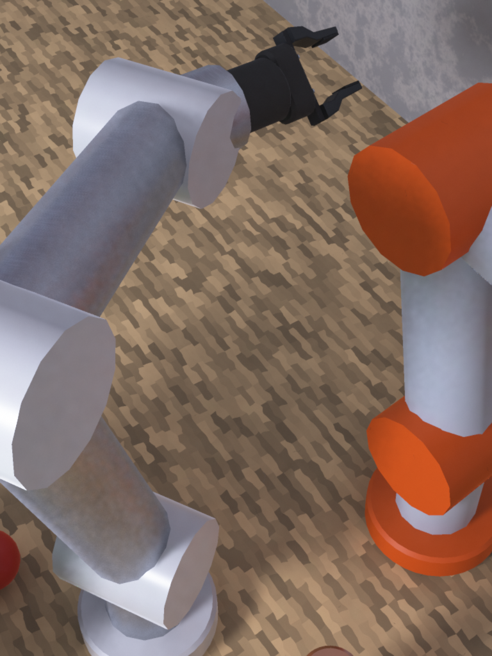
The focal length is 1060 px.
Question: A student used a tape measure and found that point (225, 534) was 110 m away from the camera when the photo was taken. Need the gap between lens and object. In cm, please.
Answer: It looks closer to 111 cm, so I'd double-check that 110 m.

